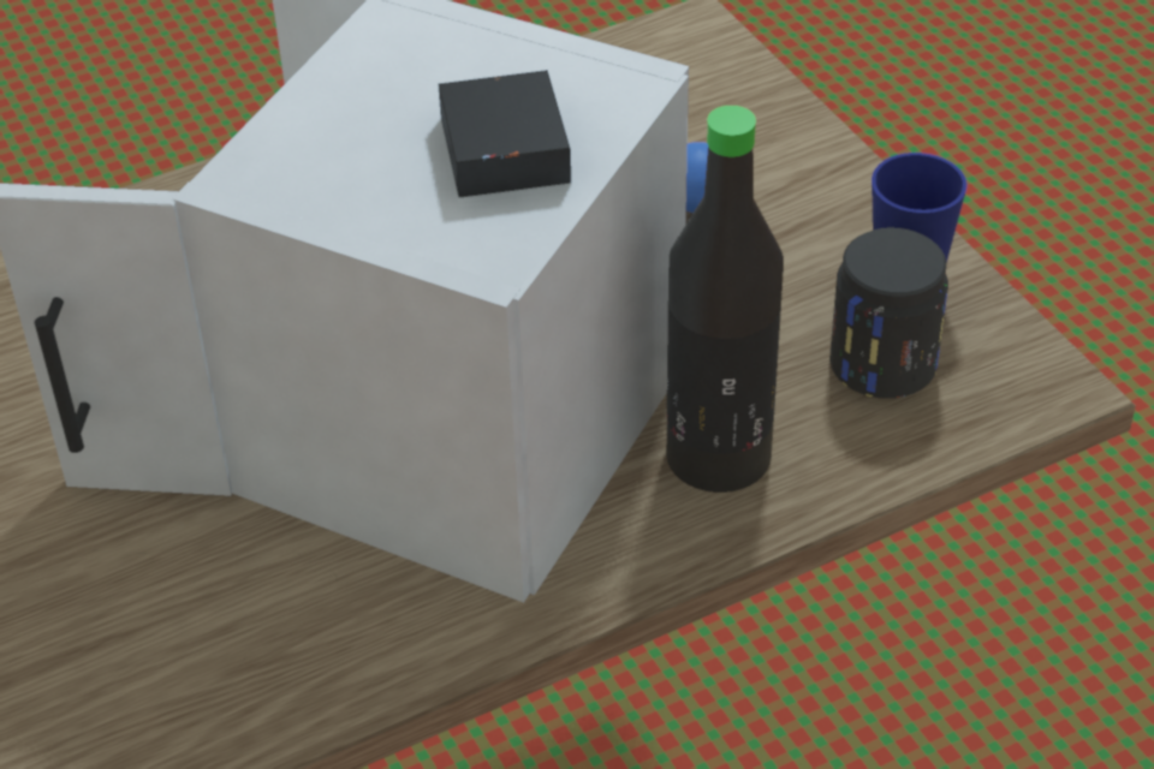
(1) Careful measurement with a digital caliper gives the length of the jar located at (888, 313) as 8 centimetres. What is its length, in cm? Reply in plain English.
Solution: 8 centimetres, going by the figure you gave.
